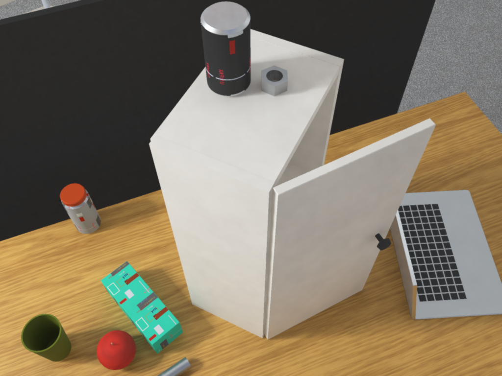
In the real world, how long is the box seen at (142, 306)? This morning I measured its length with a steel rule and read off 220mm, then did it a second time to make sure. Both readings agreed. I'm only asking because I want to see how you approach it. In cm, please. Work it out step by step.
Actual size ≈ 22.0 cm (given)
There's nothing to calculate: the length is 22.0 cm.
